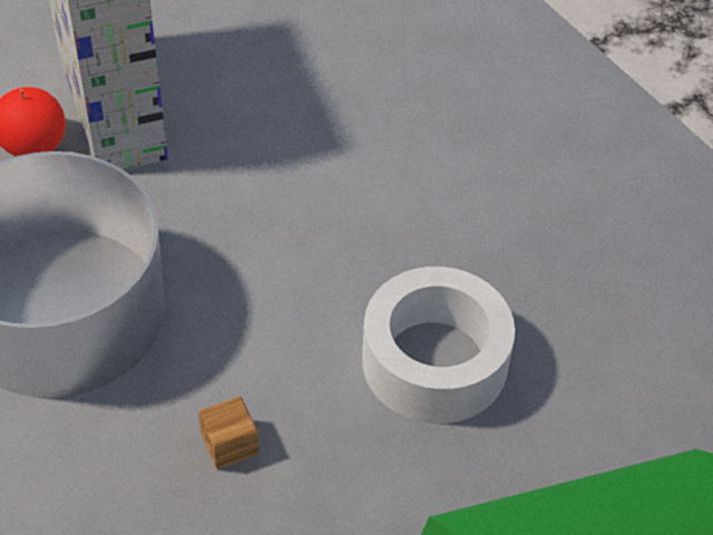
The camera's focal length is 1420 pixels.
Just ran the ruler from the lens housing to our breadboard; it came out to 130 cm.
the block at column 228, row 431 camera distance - 102.9 cm.
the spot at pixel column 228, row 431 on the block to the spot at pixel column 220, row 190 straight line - 26.6 cm.
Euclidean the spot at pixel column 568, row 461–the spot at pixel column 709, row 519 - 53.1 cm.
